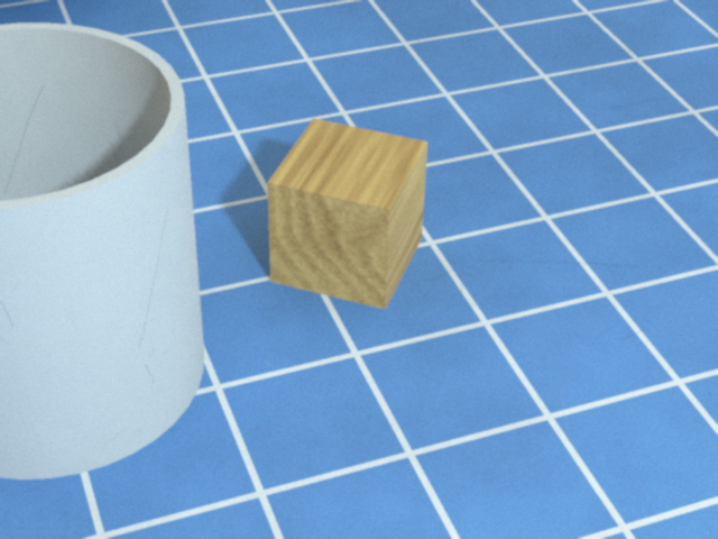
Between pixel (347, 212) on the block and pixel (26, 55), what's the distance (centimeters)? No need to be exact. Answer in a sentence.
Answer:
The vector from pixel (347, 212) on the block to pixel (26, 55) has a length of 9 centimeters.
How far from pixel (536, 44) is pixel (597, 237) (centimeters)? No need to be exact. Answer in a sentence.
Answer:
Measured in 3D, the distance from pixel (597, 237) to pixel (536, 44) is 12 centimeters.
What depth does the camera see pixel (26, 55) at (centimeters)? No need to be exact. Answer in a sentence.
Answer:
The z-distance from the camera to pixel (26, 55) is 32 centimeters.
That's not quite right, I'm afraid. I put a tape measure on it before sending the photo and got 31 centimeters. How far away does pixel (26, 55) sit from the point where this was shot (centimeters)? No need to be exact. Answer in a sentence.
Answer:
Pixel (26, 55) has a depth from the camera of 31 centimeters.
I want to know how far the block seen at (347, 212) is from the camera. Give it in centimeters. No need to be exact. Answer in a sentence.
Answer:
Seen from the camera, the block seen at (347, 212) lies at a depth of 33 centimeters.
